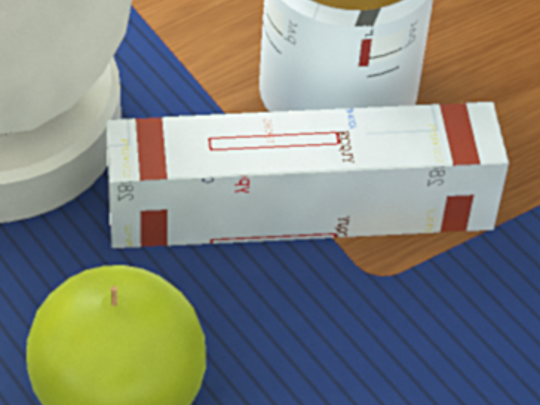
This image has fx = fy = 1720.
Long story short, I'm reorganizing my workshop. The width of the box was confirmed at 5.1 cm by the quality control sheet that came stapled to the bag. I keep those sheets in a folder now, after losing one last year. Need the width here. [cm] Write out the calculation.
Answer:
Actual size ≈ 5.1 cm (given)
There's nothing to calculate: the width is 5.1 cm.
